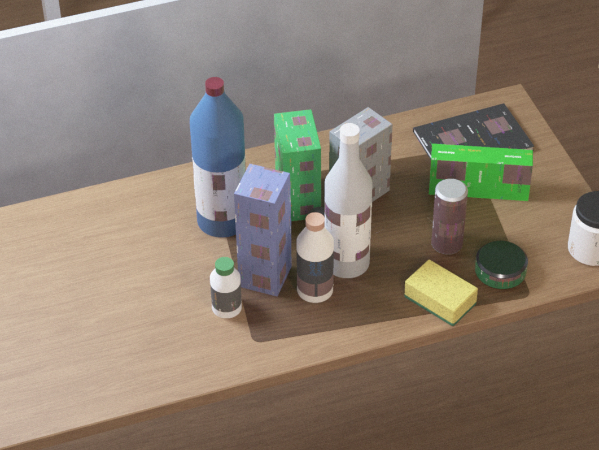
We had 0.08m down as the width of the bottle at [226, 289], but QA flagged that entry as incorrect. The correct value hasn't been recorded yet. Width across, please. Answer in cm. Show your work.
Distance from the camera ~ 257.2 cm
Edge pixels: (210, 288), (241, 286)
Apparent size = sqrt((241 - 210)**2 + (288 - 286)**2) = 31 px
Focal length ~ 1600 px
True size = distance from the camera * apparent size / focal length = 257.2 * 31 / 1600 = 5.0 cm
